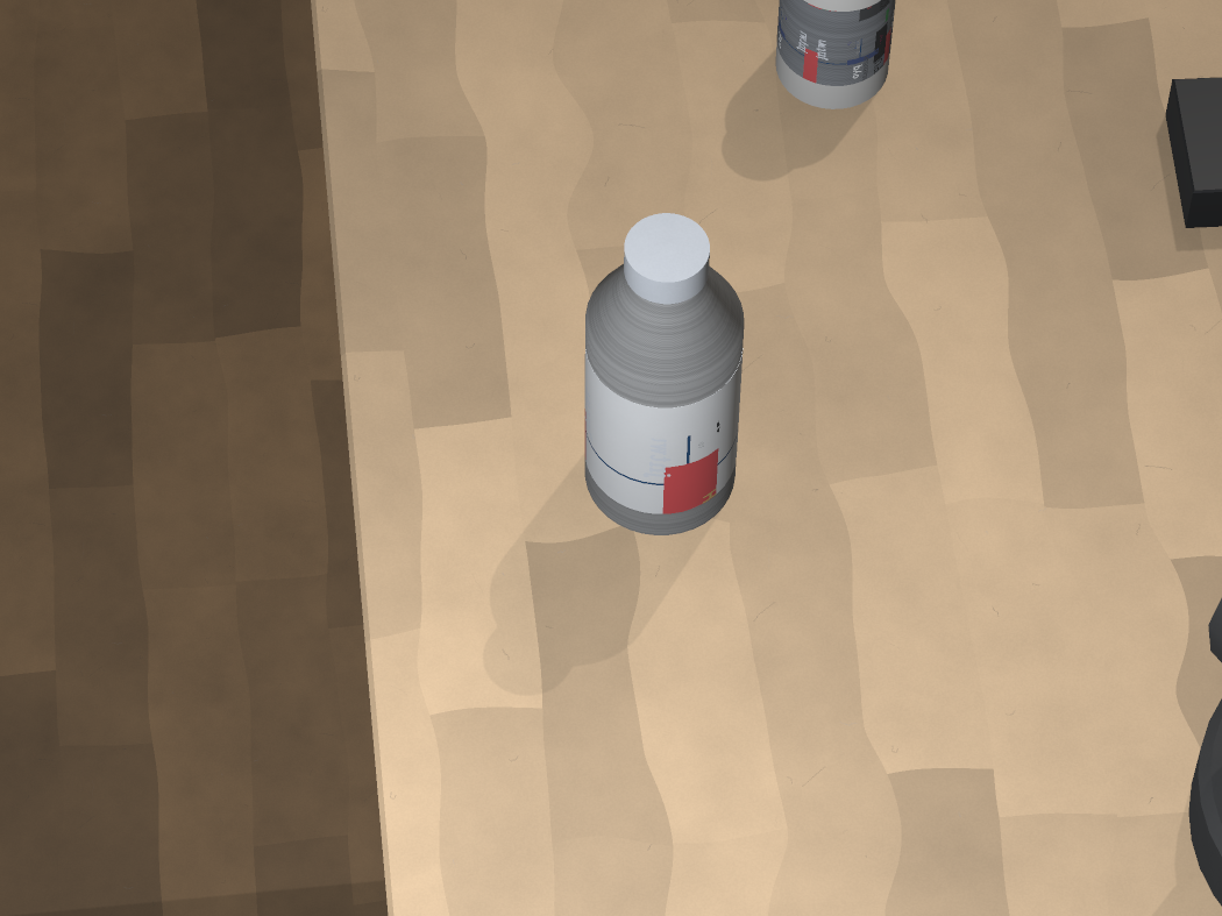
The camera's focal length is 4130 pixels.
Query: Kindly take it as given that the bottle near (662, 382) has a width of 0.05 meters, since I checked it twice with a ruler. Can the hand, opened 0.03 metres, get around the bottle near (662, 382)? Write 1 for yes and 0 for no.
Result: 0
